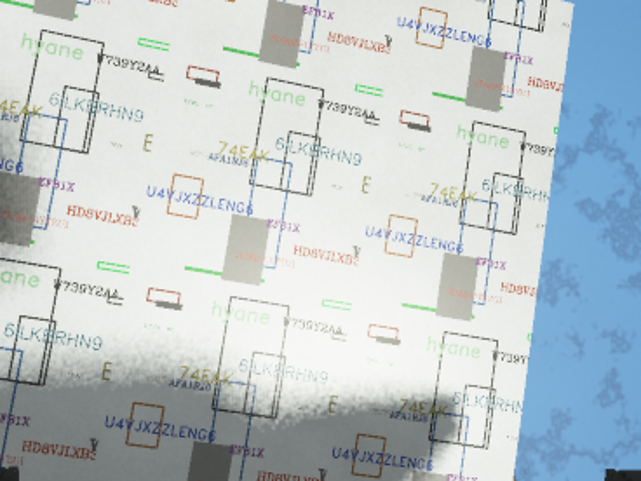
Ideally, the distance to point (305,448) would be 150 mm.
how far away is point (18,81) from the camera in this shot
The depth is 176 mm.

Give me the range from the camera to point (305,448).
185 mm from the camera.

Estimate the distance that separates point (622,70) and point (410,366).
That's roughly 102 mm.

